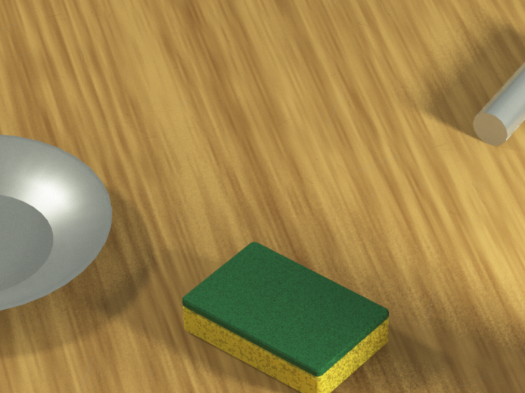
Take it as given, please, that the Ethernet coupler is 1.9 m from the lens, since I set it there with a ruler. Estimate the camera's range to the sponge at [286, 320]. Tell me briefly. Roughly 1.65 m from the viewpoint.
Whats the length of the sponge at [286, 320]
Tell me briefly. around 0.12 m
